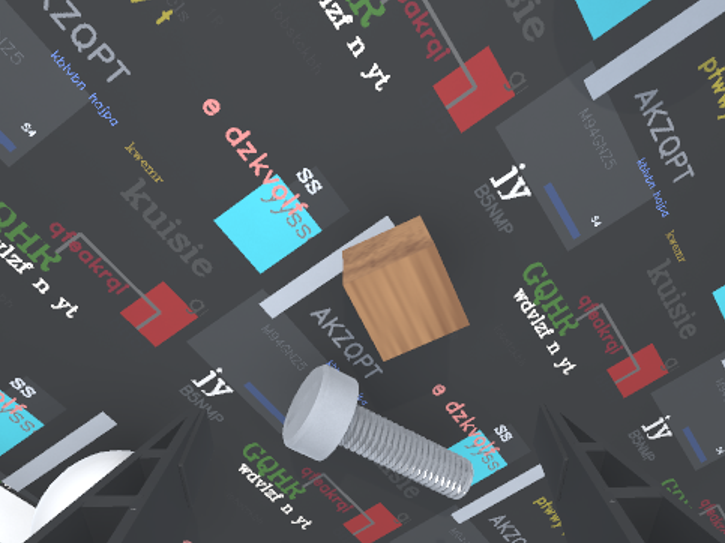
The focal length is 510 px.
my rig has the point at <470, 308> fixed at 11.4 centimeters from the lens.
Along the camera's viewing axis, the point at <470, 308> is 11.4 centimeters out.
